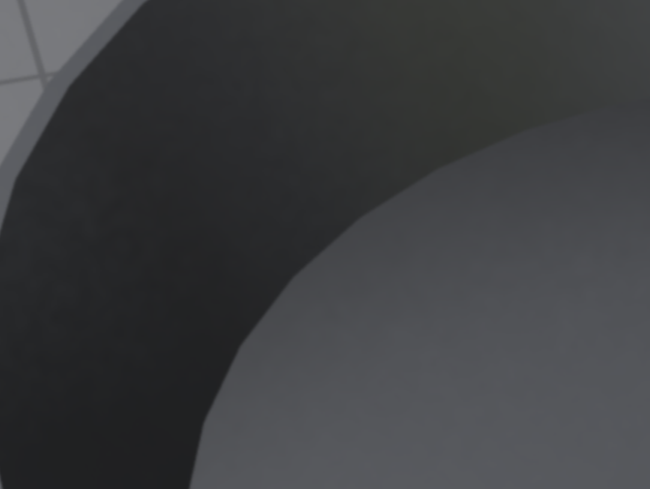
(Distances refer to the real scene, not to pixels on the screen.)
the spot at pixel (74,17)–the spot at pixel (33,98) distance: 2.1 cm
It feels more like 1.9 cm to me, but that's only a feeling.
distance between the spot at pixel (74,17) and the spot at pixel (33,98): 2.1 cm
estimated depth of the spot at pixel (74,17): 58 cm
